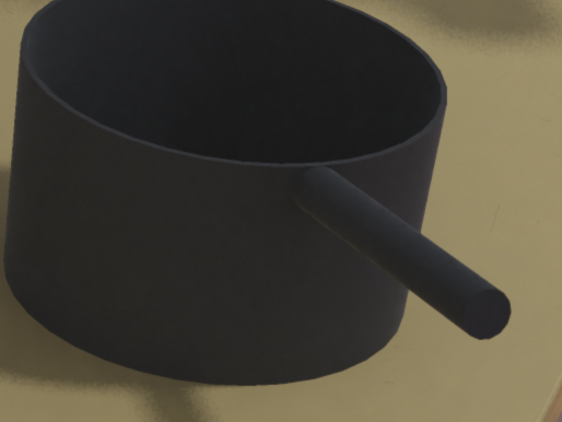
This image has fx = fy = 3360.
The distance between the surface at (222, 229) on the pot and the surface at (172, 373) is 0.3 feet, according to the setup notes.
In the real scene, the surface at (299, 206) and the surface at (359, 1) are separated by 1.7 feet, point to point.
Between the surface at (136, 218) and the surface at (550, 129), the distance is 1.4 feet.
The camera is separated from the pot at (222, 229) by 5.6 feet.
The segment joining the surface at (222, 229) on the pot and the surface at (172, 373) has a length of 0.3 feet.
